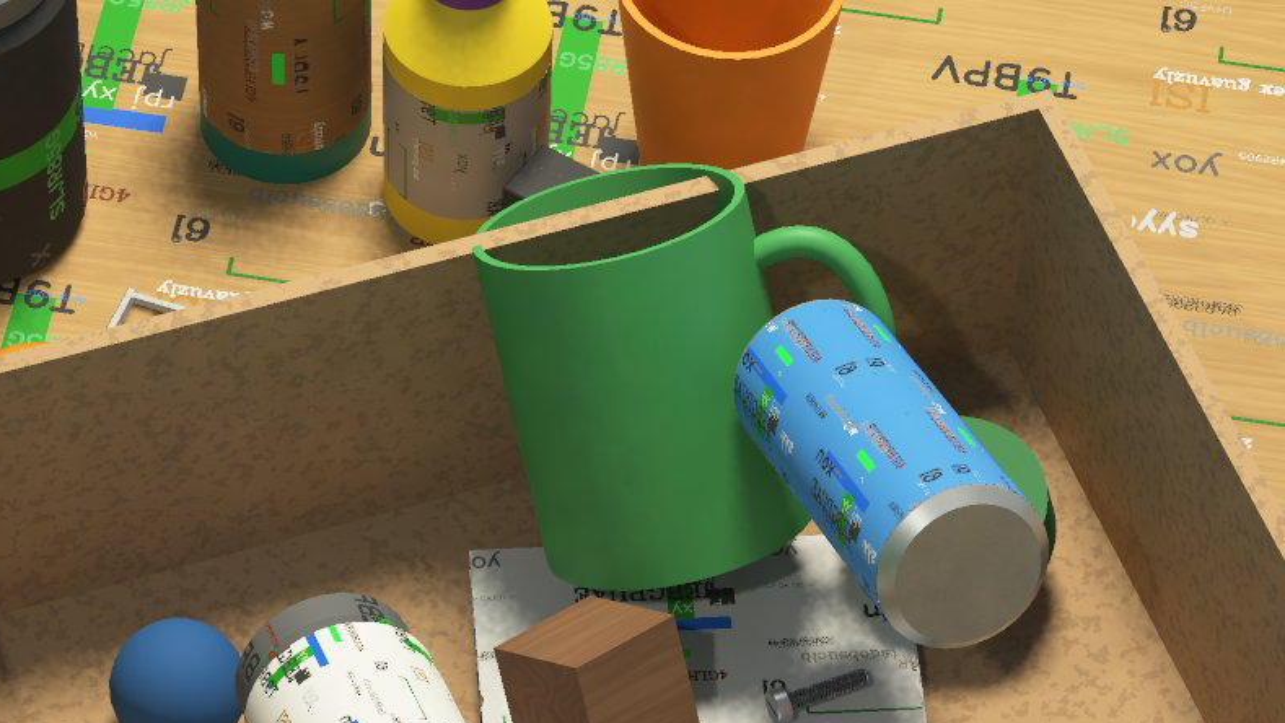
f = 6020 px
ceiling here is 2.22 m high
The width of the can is 0.05 m.
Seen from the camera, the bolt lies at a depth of 1.87 m.
